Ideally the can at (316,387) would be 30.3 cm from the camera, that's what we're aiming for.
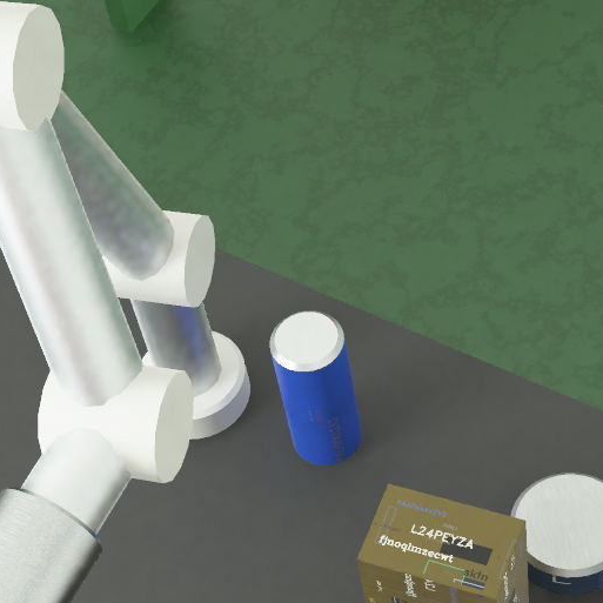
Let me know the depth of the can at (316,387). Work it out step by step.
Actual size ≈ 5.2 cm
Opposite edges: (281, 395), (352, 381)
Size in the image = sqrt((352 - 281)^2 + (395 - 381)^2) = 72 px
Focal length ≈ 1710 px
Distance from the camera = focal length * actual size / size in the image = 1710 * 5.2 / 72 = 123.5 cm
